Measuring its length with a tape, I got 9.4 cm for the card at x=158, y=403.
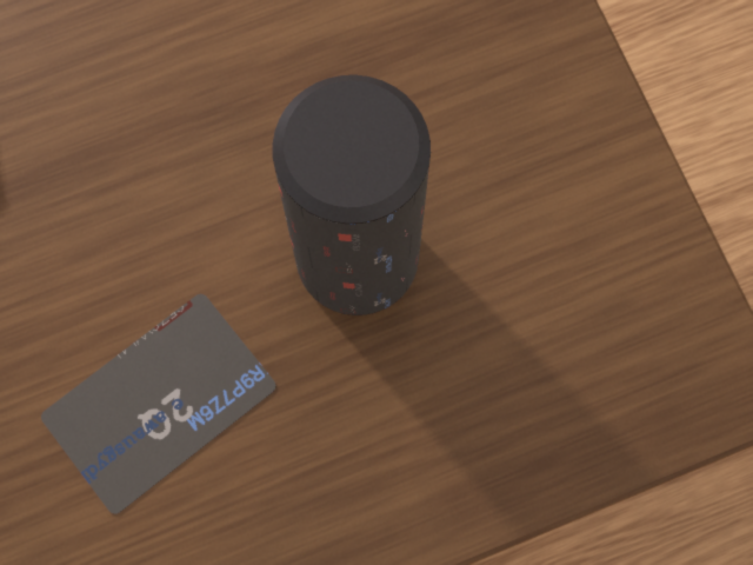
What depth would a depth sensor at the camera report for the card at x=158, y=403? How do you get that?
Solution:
Physical size = 9.4 cm (from the question)
Edges: (76, 465), (241, 340)
Apparent size = √((241 − 76)² + (465 − 340)²) = 207 px
Focal length ≈ 1240 px
Distance = focal length × physical size / apparent size = 1240 × 9.4 / 207 = 56.3 cm
